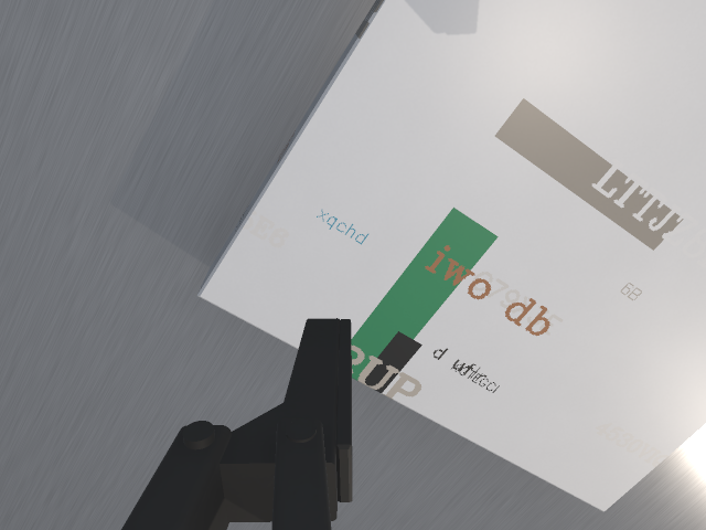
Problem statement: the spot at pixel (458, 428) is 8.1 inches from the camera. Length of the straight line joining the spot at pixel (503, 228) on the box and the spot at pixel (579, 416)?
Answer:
Around 3.2 inches.
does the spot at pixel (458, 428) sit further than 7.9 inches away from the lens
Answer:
Yes.
